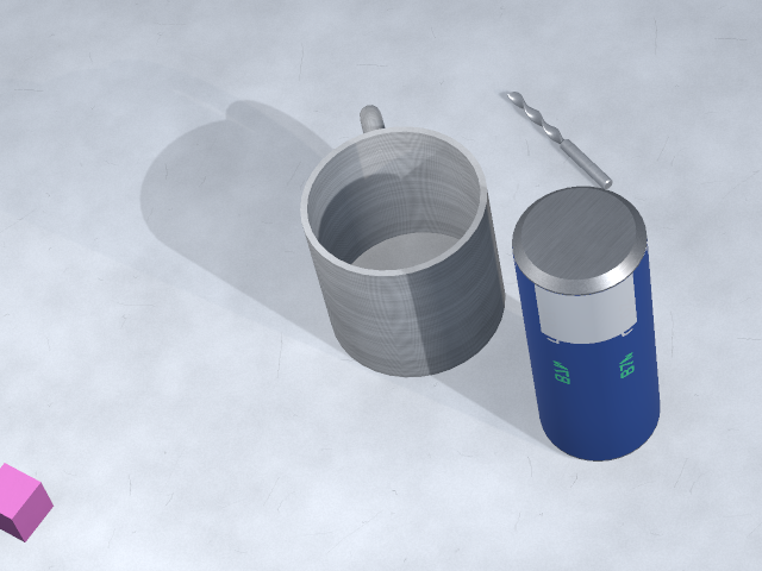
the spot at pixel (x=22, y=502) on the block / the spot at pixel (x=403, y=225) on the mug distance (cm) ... 22
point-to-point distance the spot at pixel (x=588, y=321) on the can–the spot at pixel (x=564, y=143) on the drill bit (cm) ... 20.7
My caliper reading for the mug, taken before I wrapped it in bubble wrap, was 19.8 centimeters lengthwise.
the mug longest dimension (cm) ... 19.8
